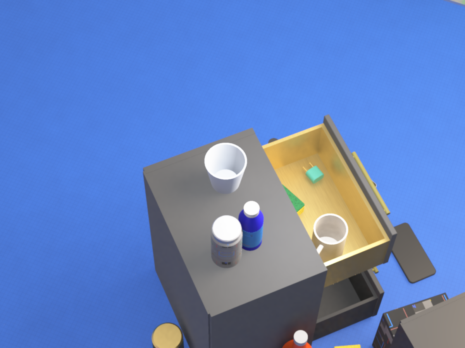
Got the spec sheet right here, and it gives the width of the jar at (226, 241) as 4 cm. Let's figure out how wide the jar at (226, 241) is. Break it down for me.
Actual size ≈ 4.0 cm (your figure)
So the width is 4.0 cm.
